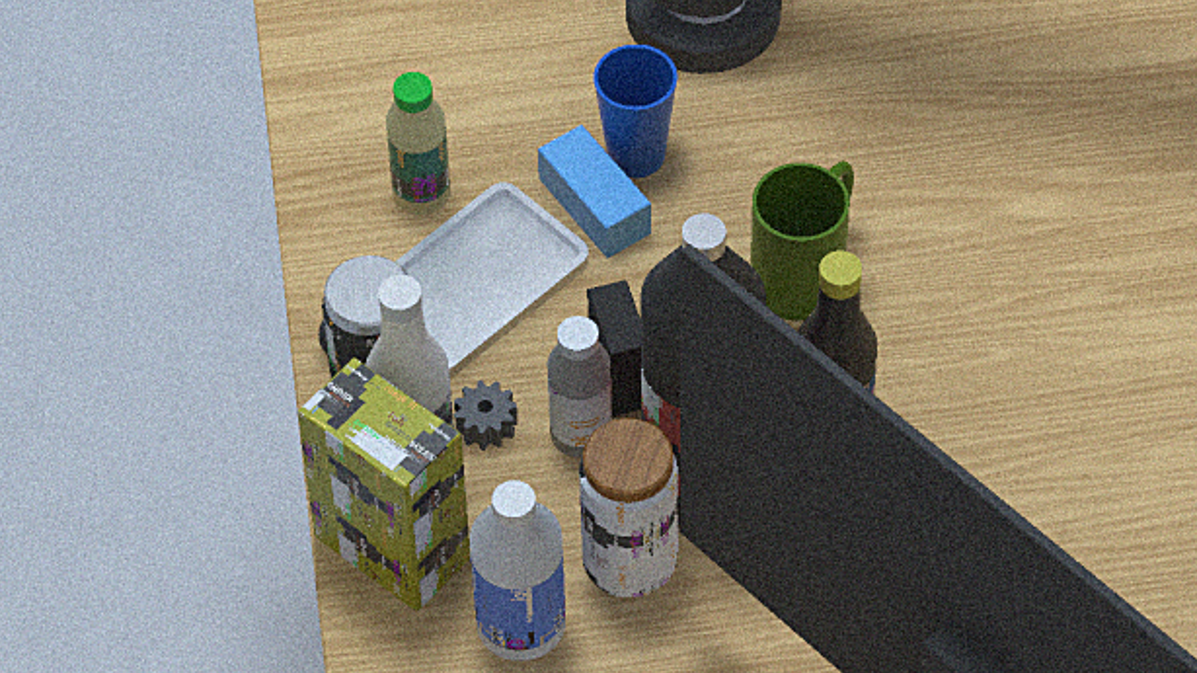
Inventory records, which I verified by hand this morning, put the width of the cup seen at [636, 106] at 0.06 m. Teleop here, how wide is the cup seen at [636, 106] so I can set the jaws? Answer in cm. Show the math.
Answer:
Real size = 6.0 cm (given)
There's nothing to calculate: the width is 6.0 cm.
